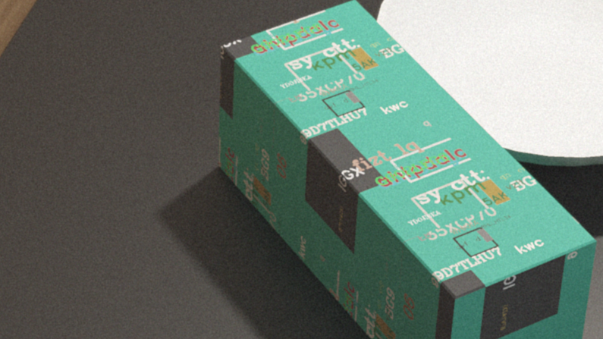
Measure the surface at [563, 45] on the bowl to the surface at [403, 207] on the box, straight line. 22.9 cm
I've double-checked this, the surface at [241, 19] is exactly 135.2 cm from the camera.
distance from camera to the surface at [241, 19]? 135.2 cm
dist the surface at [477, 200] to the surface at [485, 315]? 5.4 cm
